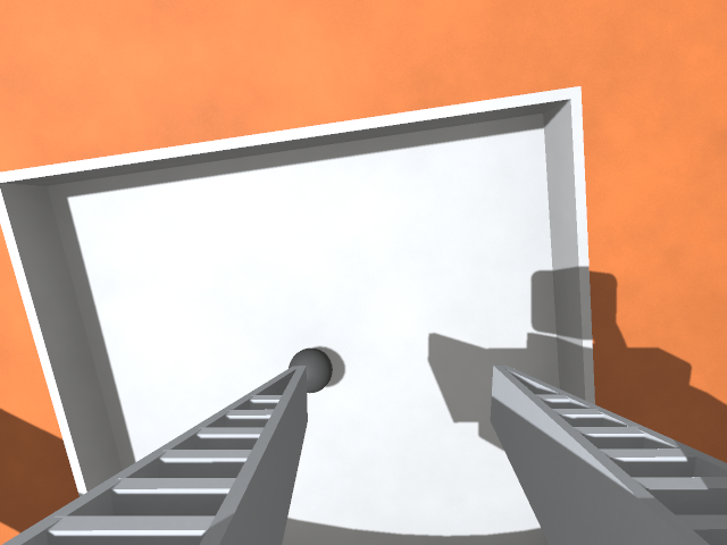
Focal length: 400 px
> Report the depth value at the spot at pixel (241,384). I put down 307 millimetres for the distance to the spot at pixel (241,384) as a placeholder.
247 millimetres
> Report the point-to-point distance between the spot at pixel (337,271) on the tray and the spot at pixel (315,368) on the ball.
57 millimetres
